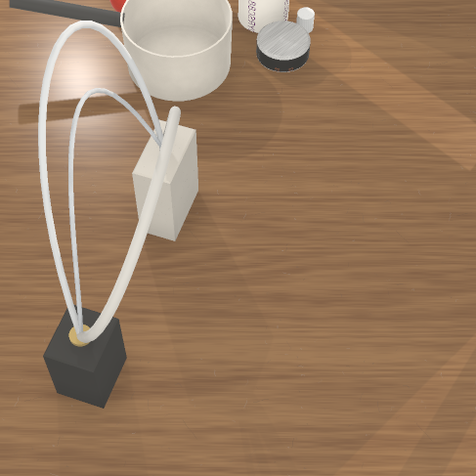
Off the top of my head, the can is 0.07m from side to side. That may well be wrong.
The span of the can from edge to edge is 0.08m.
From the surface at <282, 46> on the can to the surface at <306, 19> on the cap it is 0.08m.
